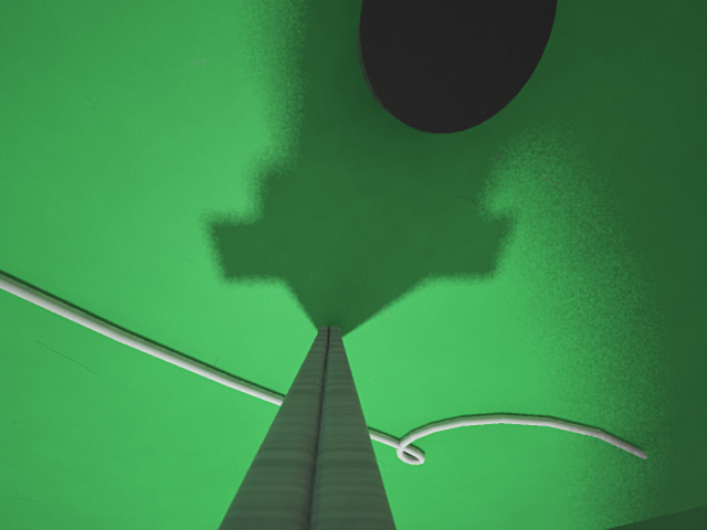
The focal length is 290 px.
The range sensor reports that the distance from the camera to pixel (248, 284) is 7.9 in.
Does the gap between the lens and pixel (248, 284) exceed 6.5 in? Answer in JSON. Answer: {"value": true}
